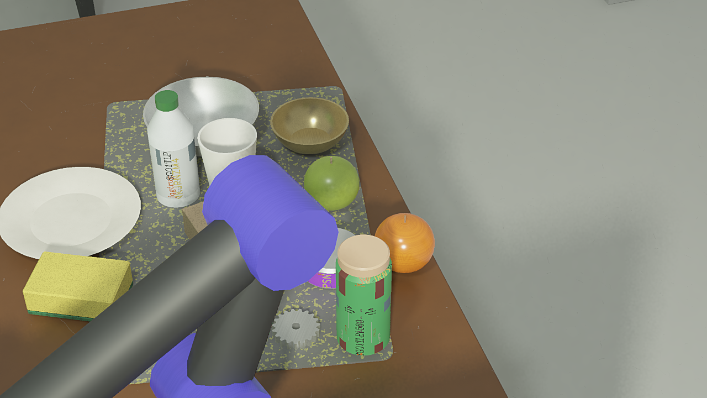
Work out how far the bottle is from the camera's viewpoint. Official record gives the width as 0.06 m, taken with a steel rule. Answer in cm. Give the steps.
True size ≈ 6.0 cm, as given
Edges: (150, 151), (194, 145)
Size in the image = √((194 - 150)² + (151 - 145)²) = 44 px
Focal length ≈ 1230 px
Depth = focal length × true size / size in the image = 1230 × 6.0 / 44 = 167.7 cm
